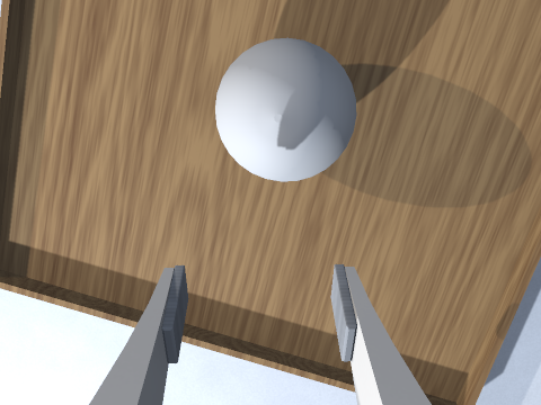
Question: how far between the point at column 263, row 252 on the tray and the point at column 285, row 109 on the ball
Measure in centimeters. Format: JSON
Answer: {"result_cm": 6.7}

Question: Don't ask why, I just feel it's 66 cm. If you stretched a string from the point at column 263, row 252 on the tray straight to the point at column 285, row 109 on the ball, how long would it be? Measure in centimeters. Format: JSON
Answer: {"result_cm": 6.7}

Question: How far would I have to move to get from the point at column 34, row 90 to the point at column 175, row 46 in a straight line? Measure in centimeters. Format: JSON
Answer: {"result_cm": 5.2}

